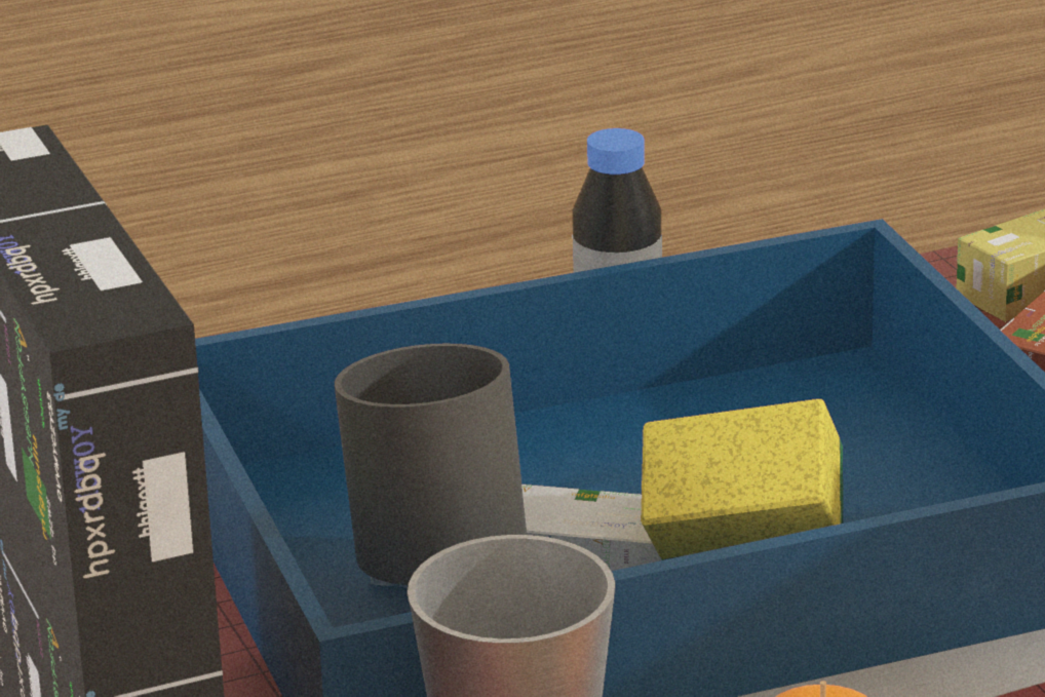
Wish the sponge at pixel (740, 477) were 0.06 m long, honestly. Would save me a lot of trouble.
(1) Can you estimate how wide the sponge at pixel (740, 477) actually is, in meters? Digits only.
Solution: 0.06
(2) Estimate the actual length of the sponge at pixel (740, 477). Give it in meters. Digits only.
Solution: 0.09
